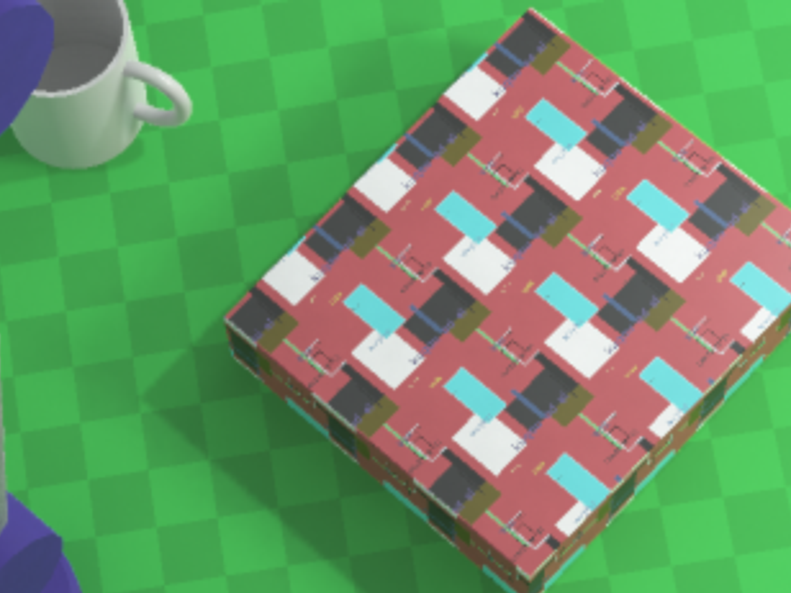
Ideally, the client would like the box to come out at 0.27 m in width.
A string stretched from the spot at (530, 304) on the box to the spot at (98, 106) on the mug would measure 0.27 m.
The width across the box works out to 0.26 m.
